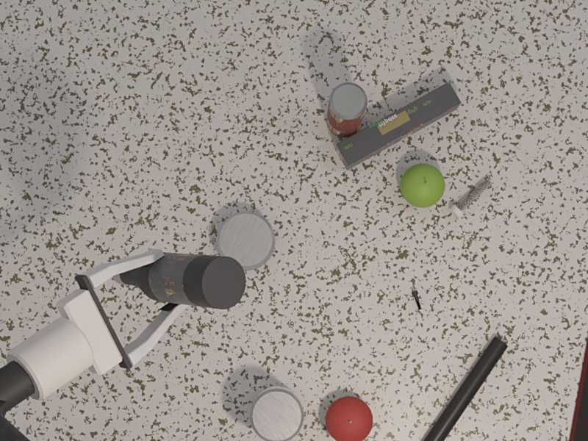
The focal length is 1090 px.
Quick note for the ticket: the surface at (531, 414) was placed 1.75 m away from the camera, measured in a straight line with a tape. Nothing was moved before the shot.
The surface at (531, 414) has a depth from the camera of 1.75 m.
